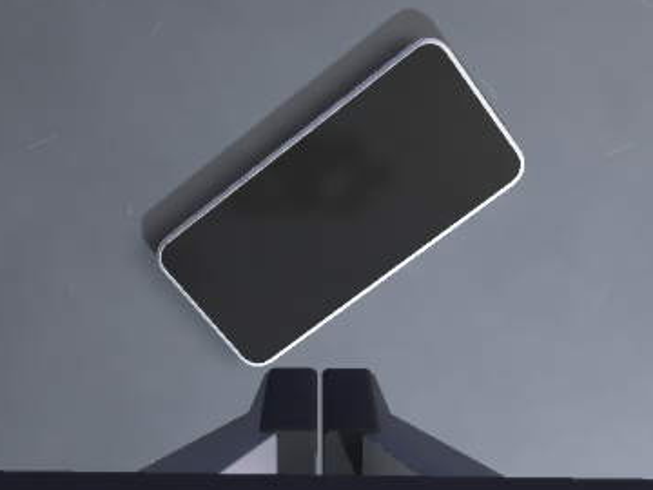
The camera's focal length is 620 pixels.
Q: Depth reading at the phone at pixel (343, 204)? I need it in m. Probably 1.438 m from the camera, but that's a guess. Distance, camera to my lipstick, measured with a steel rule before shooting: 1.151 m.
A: 0.245 m.
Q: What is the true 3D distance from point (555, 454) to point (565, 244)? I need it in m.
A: 0.101 m.
